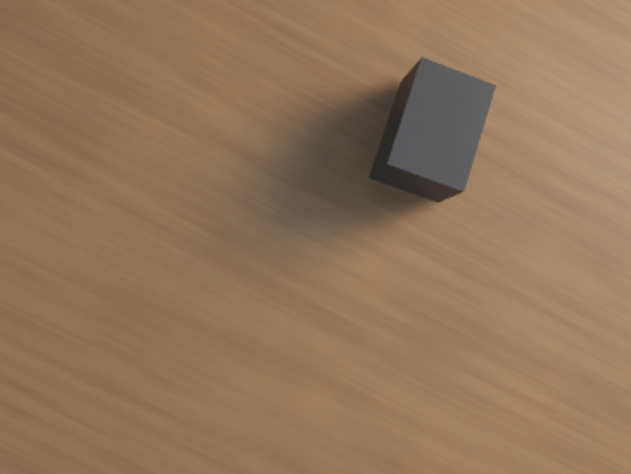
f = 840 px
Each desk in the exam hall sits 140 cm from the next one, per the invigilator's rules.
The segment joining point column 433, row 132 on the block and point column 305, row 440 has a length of 15.2 cm.
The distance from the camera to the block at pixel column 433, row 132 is 37 cm.
